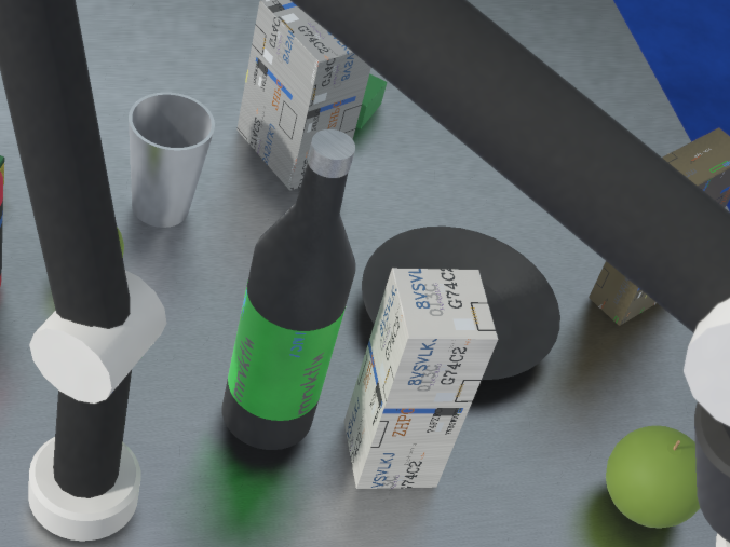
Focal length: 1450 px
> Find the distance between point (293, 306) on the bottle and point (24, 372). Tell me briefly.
roughly 0.266 metres
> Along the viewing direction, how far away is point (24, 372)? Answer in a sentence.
It's roughly 1.171 metres from the lens.
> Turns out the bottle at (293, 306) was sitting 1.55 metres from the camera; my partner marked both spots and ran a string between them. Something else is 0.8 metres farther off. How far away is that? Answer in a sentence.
It works out to 2.35 metres.
